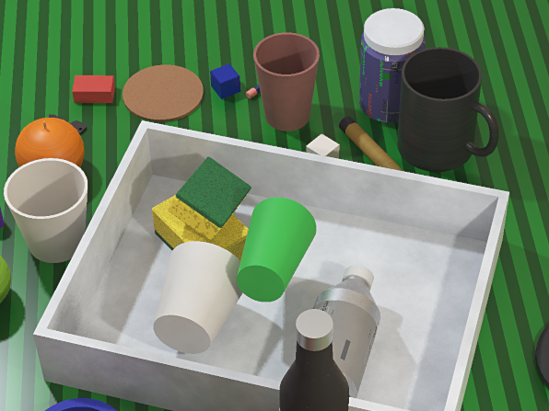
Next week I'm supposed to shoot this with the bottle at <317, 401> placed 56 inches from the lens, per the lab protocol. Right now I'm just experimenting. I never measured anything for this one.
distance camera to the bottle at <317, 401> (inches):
47.1
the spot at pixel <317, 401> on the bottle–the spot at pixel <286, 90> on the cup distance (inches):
19
